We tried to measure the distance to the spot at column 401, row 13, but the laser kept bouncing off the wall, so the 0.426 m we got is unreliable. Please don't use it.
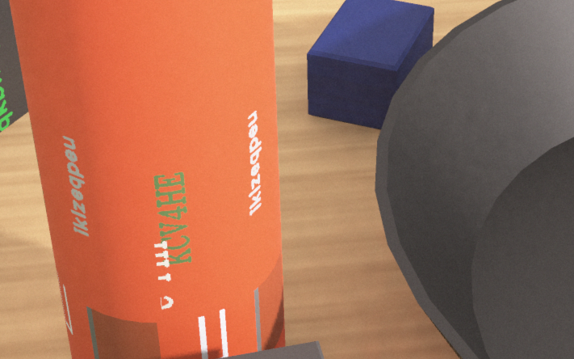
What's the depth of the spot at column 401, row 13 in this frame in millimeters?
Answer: 428
